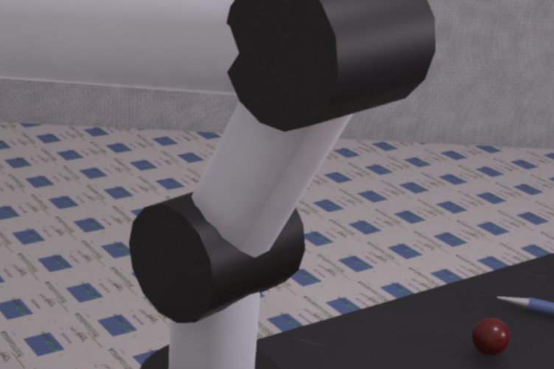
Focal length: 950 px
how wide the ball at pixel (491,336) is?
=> Around 3.8 cm, I'd say.
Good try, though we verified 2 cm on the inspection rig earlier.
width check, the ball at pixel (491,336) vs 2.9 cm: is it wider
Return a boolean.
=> false
